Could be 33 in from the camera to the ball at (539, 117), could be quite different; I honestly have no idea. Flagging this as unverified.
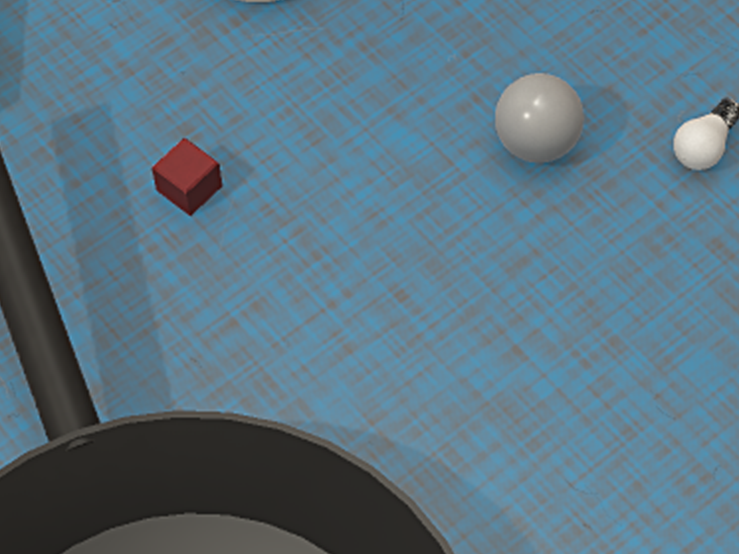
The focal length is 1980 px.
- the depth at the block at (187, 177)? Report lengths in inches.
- ~34.4 in
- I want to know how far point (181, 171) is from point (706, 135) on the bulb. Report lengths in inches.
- ~9.2 in
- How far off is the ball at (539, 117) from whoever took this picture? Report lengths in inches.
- ~34.1 in
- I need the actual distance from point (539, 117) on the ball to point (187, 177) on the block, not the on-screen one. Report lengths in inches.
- ~6.2 in
